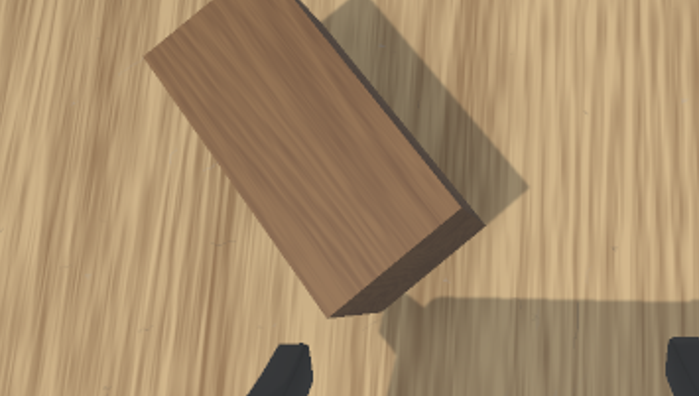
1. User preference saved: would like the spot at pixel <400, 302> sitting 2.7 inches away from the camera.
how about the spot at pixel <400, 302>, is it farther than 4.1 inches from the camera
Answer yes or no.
yes
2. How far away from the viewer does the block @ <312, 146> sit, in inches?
4.8 inches
